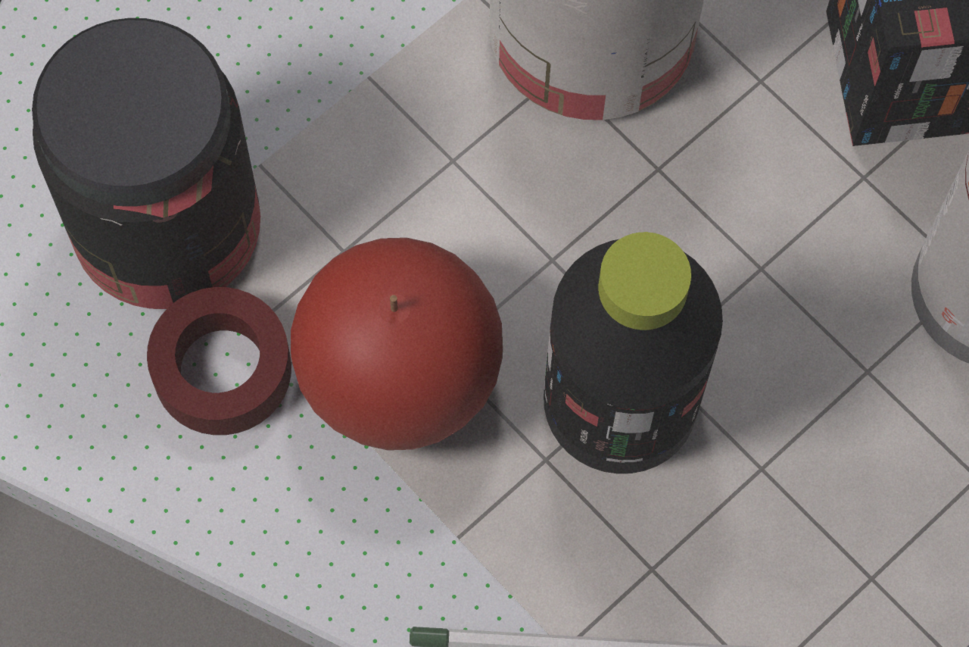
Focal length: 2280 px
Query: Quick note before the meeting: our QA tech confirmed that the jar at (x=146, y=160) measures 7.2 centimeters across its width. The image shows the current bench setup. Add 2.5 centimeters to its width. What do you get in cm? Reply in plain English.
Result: That comes to 9.7 centimeters.
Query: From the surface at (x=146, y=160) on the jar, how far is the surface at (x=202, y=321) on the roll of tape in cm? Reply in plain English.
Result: 10.1 centimeters
